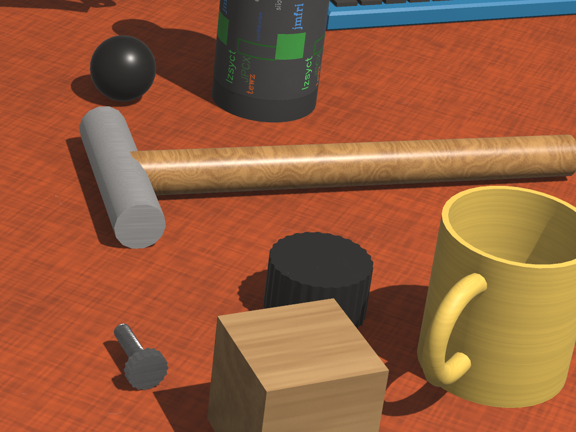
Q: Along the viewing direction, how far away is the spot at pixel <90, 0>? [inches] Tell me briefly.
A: Roughly 42.4 inches.
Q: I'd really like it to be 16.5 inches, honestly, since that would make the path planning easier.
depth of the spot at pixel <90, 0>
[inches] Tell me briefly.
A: Maybe 42.4 inches.
